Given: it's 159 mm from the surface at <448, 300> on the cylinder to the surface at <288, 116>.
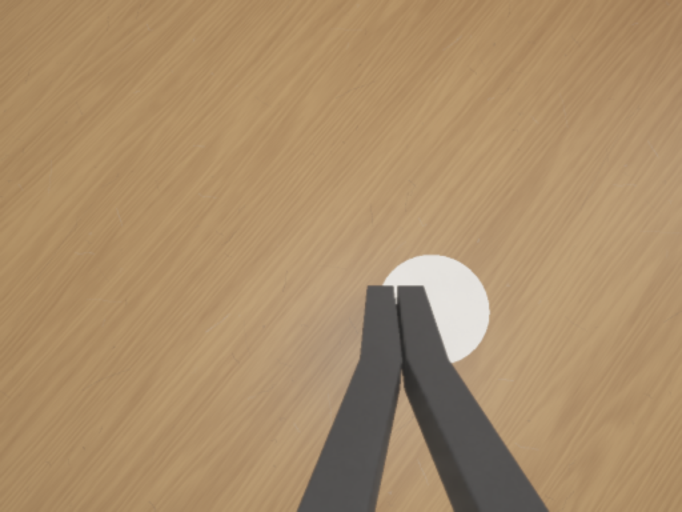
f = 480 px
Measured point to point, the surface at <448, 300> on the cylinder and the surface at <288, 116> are 159 mm apart.
